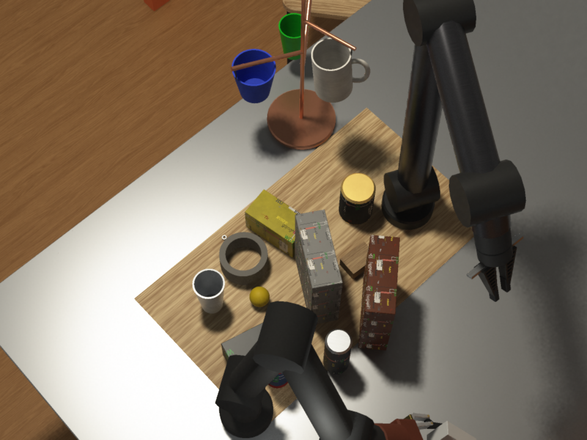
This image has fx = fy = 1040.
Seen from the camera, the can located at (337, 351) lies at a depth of 2.02 metres.
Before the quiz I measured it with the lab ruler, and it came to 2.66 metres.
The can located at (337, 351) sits 2.66 metres from the camera.
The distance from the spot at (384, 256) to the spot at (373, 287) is 0.09 metres.
